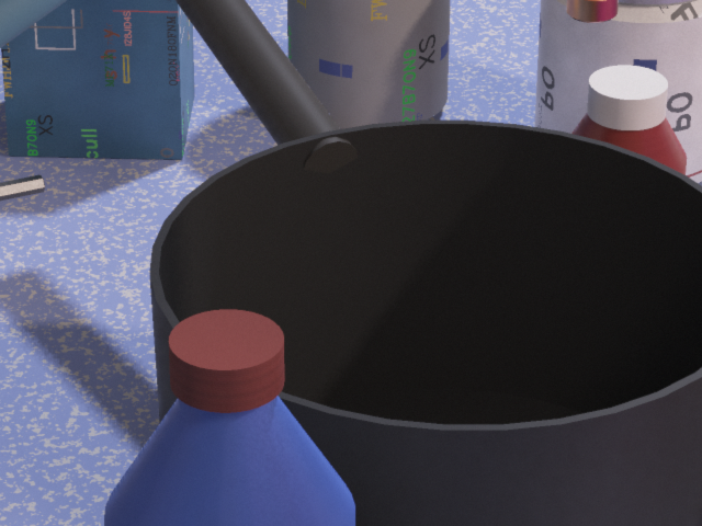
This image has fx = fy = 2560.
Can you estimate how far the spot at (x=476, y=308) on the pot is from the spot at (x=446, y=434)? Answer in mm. 208
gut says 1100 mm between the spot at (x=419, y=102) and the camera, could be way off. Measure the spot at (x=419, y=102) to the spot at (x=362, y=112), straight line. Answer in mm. 27
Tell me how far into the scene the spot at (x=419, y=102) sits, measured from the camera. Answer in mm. 1152
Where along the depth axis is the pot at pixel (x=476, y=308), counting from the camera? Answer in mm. 953
